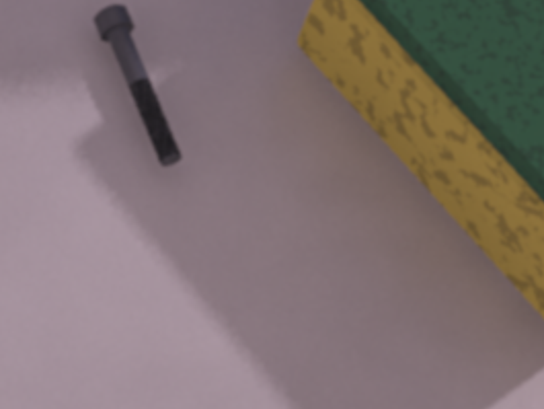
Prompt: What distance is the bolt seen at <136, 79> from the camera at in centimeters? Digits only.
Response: 46.9

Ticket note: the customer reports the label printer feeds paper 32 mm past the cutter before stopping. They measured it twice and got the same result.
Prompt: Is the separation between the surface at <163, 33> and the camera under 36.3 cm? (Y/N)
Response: N.

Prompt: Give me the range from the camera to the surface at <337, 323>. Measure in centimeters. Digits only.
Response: 46.1

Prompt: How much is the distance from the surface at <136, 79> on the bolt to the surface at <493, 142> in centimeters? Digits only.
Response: 7.7

